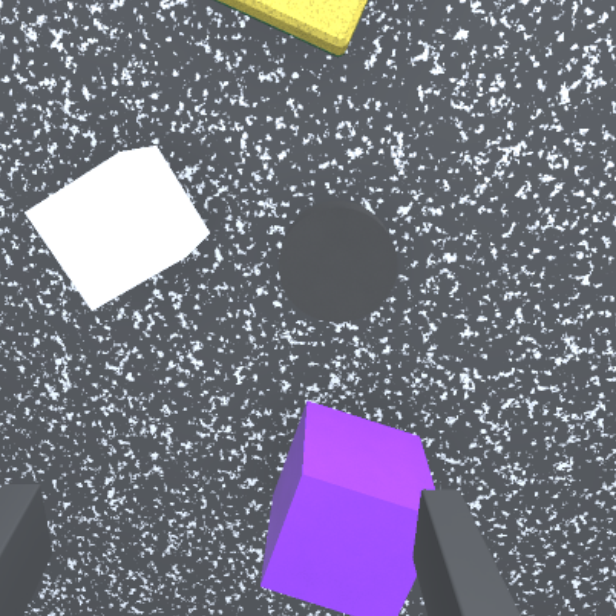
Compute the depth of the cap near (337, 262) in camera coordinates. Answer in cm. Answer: 20.5 centimeters
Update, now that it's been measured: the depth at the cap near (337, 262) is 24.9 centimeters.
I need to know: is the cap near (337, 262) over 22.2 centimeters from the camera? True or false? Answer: true
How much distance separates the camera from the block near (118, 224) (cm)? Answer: 21.8 centimeters
